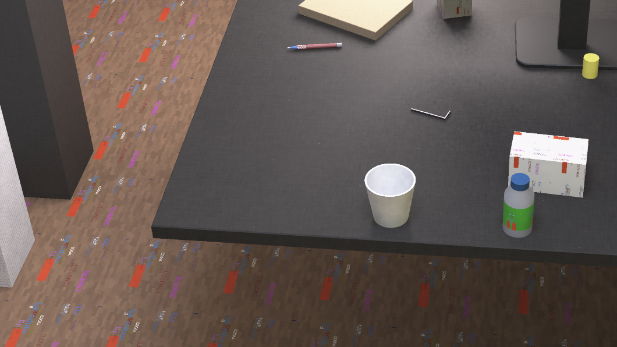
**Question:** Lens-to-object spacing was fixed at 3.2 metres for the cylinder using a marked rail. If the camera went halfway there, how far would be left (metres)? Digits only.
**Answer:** 1.6

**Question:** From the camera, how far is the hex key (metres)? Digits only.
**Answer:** 3.11

